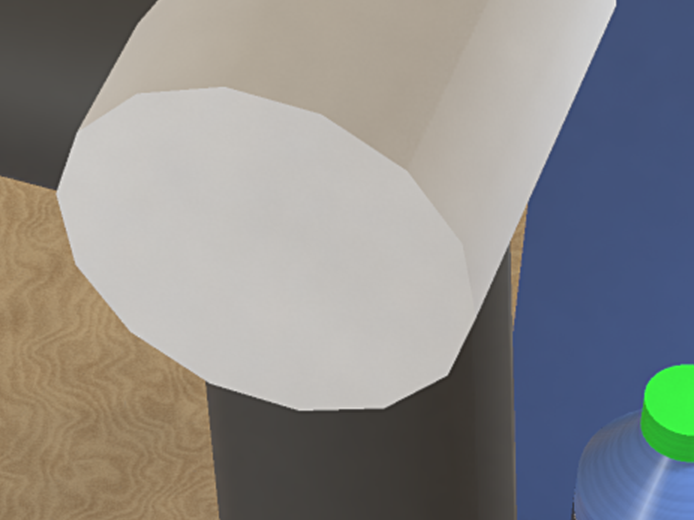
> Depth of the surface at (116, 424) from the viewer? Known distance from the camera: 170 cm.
170 cm
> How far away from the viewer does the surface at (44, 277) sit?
about 163.1 cm
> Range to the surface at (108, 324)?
about 165.4 cm
